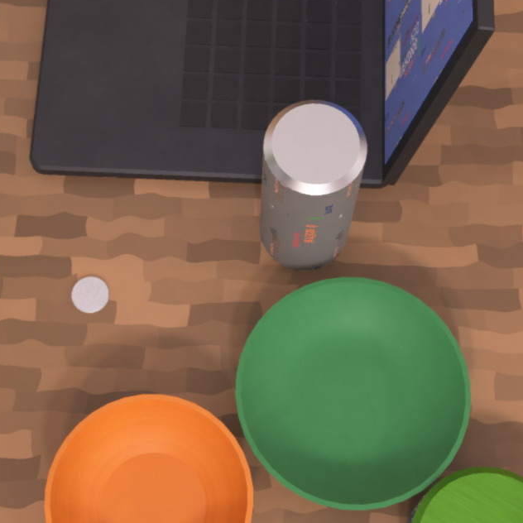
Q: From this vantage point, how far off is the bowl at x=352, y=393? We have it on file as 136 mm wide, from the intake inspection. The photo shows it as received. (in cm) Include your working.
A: Real size ≈ 13.6 cm (as stated)
Endpoints: (236, 393), (470, 393)
Size in pixels = 470 - 236 = 234 px
Focal length ≈ 1290 px
Distance from the camera = focal length · real size / size in pixels = 1290 · 13.6 / 234 = 75.0 cm
